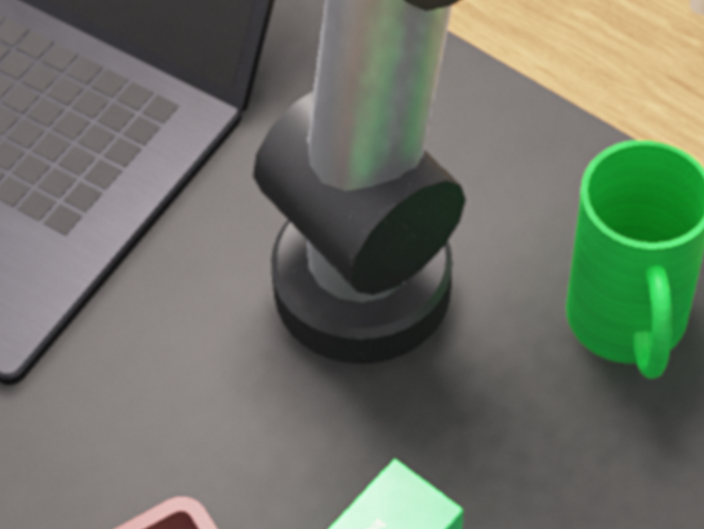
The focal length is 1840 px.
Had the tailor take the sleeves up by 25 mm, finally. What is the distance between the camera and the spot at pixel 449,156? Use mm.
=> 1094 mm
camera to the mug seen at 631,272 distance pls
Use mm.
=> 938 mm
